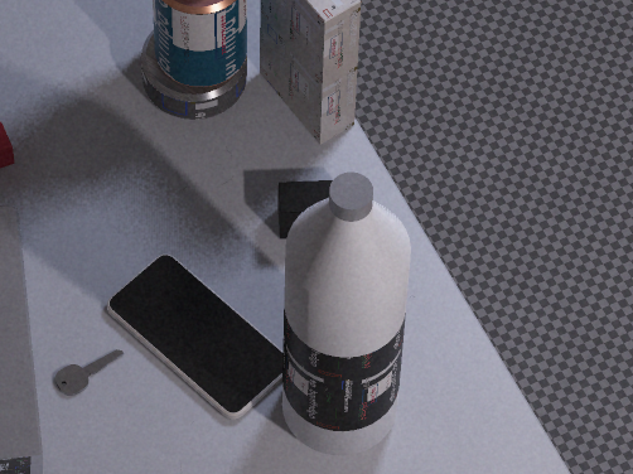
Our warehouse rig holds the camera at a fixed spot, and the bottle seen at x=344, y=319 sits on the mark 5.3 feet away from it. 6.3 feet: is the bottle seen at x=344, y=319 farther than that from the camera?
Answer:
No
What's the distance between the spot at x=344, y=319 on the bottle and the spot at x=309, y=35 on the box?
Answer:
Around 0.7 feet
